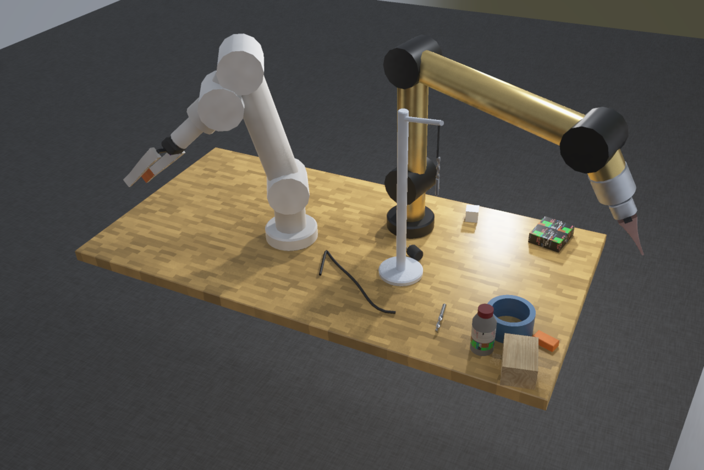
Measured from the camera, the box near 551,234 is 1.72 meters away.
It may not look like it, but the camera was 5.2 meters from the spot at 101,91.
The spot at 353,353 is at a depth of 2.91 meters.
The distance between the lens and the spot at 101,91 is 5.2 meters.
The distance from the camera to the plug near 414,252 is 1.81 meters.
